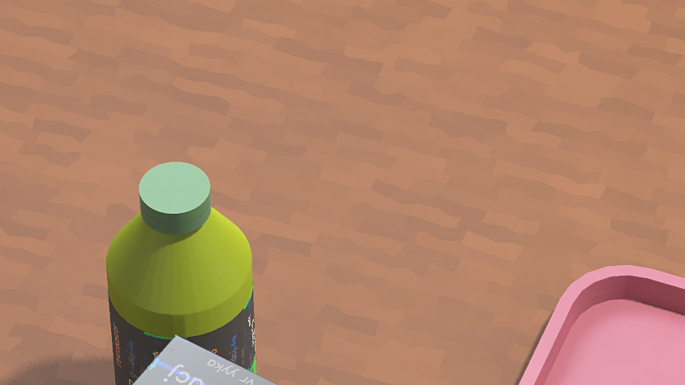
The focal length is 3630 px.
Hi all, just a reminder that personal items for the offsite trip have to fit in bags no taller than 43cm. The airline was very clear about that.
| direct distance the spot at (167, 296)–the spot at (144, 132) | 23cm |
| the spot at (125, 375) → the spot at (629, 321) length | 24cm |
